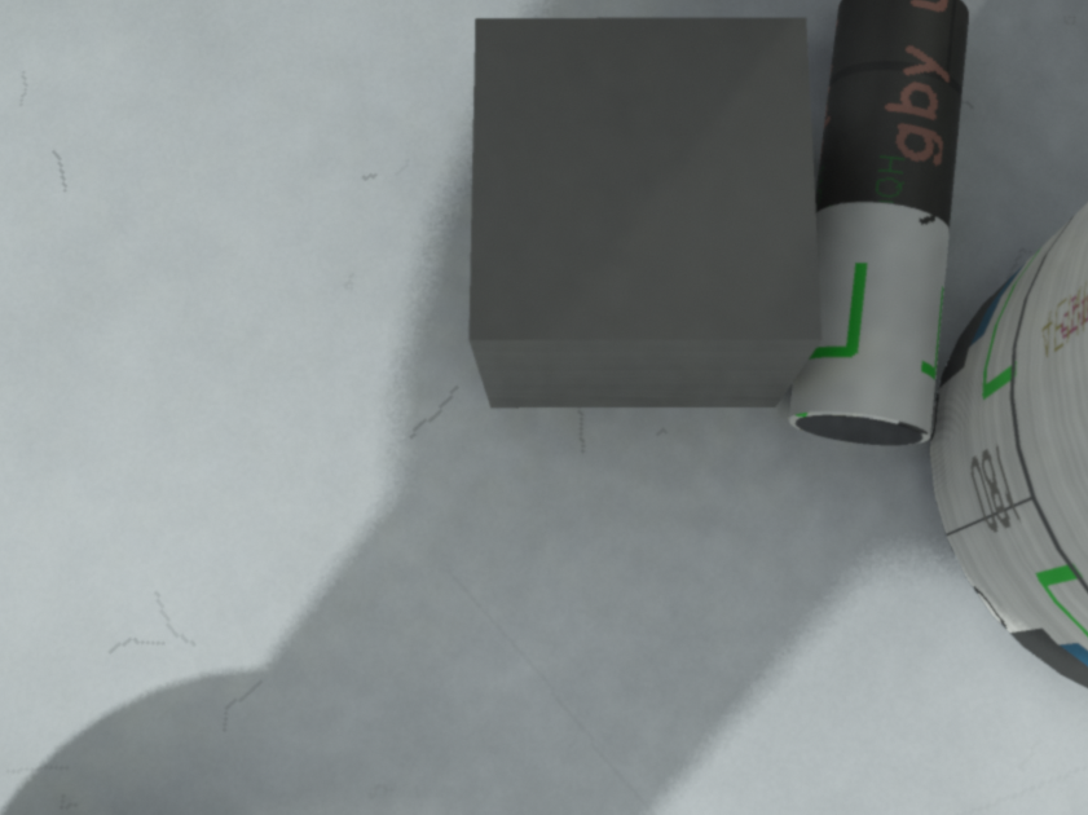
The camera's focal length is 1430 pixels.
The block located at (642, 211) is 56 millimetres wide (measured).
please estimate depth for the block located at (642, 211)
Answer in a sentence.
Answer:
It's 233 millimetres away.
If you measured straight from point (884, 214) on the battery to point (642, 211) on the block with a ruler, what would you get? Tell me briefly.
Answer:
56 millimetres
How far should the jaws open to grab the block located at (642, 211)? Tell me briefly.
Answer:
56 millimetres
